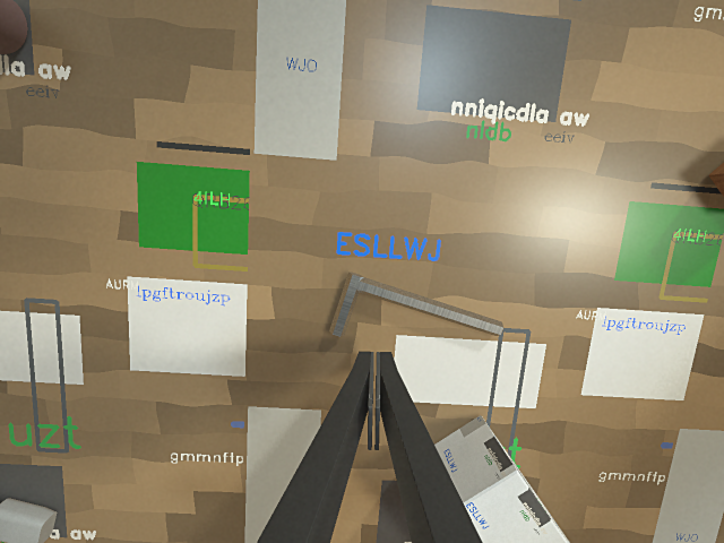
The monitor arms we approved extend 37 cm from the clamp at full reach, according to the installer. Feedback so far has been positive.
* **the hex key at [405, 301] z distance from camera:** 16.2 cm
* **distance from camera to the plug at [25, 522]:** 17.1 cm
